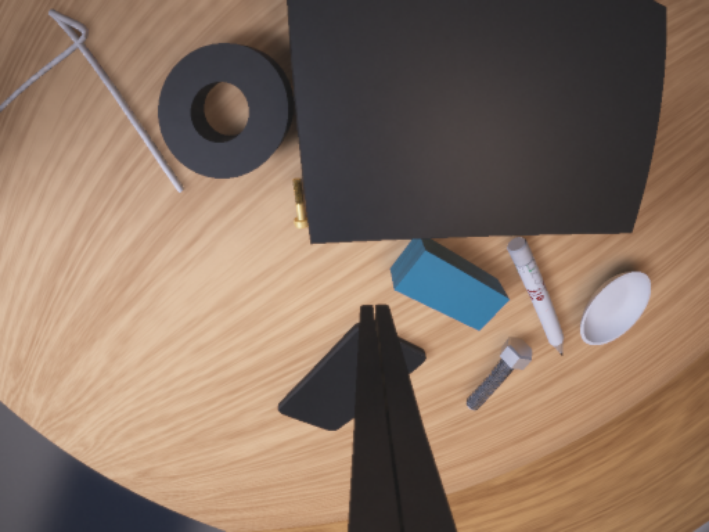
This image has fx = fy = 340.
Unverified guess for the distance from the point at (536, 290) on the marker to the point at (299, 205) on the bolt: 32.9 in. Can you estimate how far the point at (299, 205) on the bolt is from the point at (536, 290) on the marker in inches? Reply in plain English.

About 6.8 in apart.

